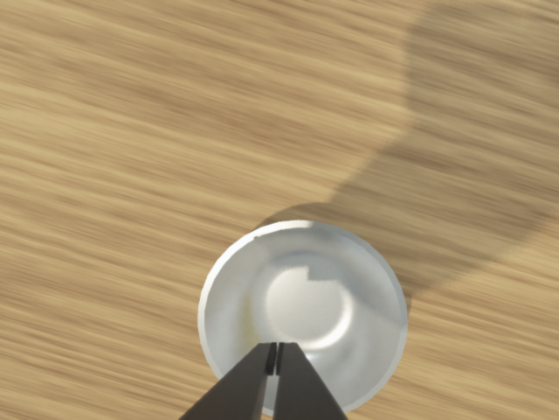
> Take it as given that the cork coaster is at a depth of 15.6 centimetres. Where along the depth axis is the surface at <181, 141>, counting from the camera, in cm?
~18.3 centimetres.
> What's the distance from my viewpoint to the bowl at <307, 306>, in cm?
~18.2 centimetres.
